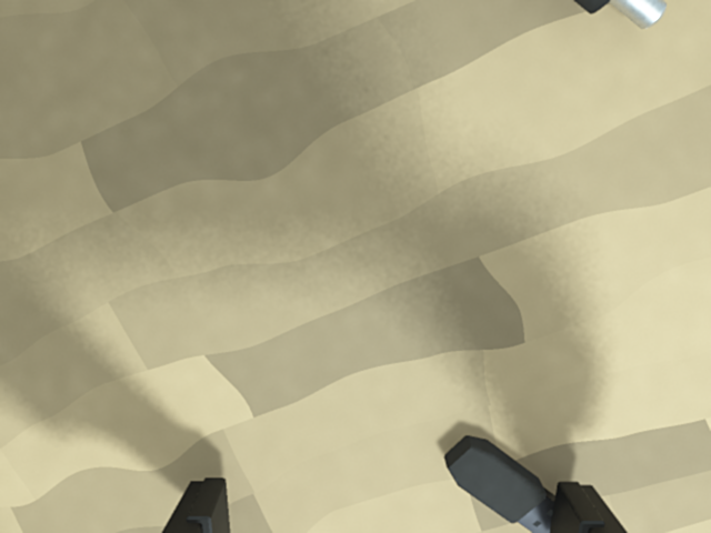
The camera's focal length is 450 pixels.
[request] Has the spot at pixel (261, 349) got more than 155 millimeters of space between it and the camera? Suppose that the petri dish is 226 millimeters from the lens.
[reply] Nope
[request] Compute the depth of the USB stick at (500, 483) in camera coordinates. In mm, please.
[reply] 124
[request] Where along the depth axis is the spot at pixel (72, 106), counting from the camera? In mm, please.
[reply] 100
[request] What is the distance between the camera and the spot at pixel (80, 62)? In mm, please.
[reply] 98
